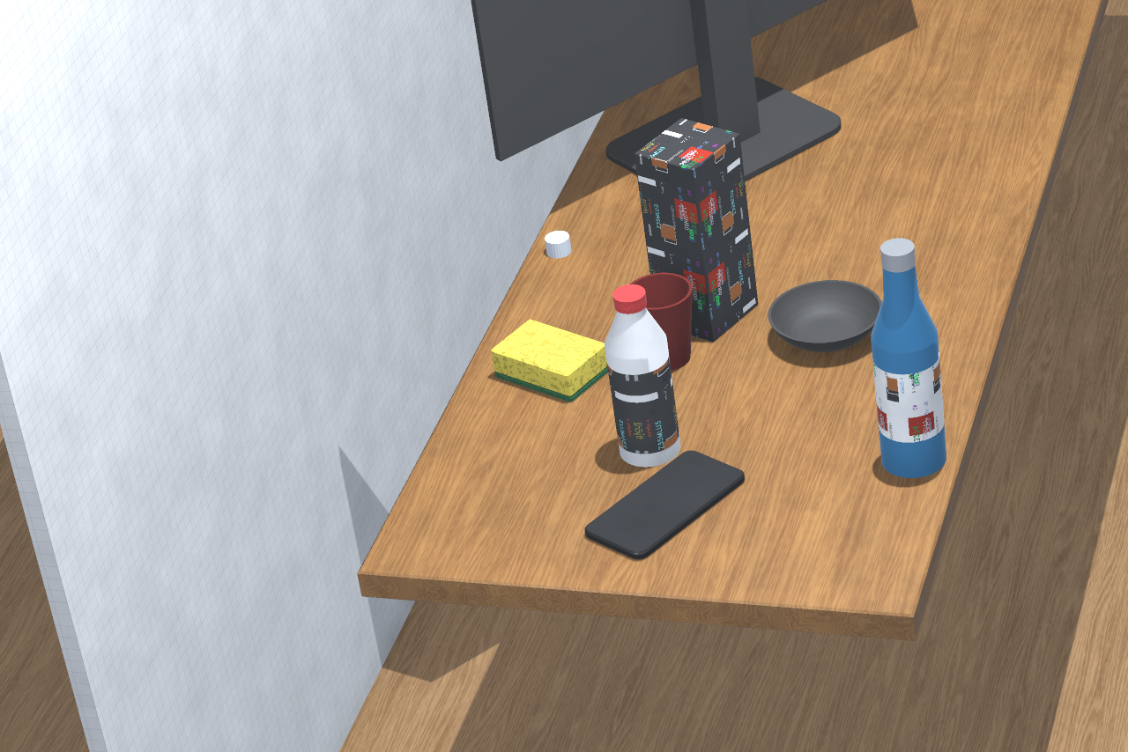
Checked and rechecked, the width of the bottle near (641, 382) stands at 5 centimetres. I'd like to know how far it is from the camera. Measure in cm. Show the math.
Actual span = 5.0 cm (your figure)
Edges: (609, 379), (671, 371)
Span in pixels = √((671 − 609)² + (379 − 371)²) = 63 px
Focal length ≈ 3180 px
Distance = focal length × actual span / span in pixels = 3180 × 5.0 / 63 = 252.4 cm
